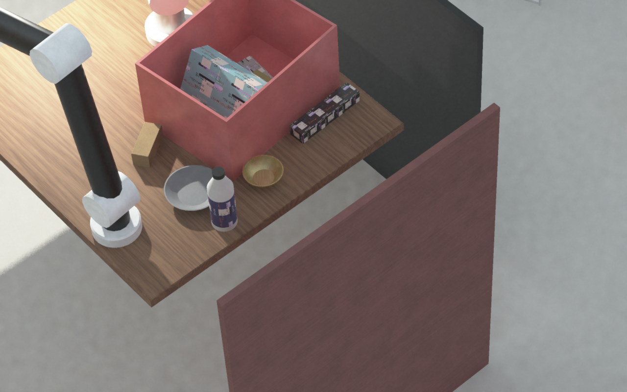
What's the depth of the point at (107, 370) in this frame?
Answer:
approximately 17.5 feet
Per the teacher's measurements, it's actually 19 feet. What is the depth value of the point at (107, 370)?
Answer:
19 feet
